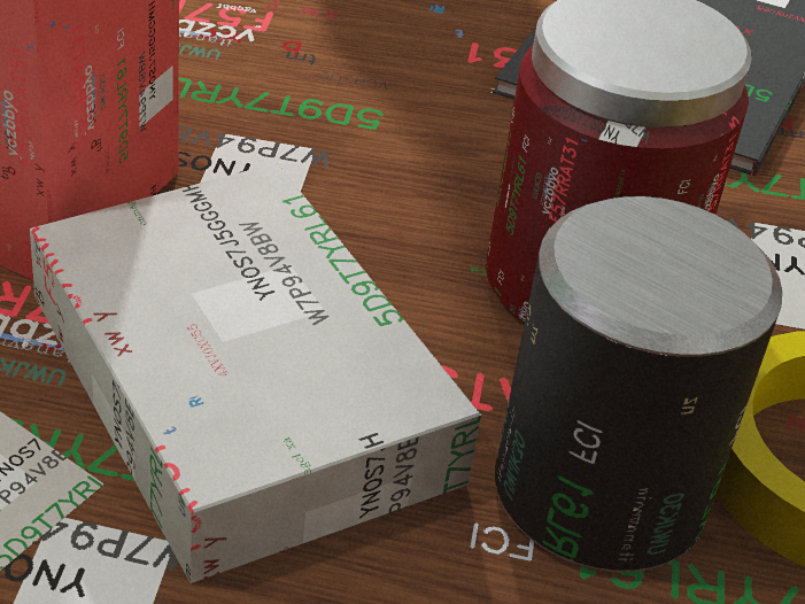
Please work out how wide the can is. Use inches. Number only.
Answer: 2.8
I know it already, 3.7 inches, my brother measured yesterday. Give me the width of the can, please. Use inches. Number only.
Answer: 3.7
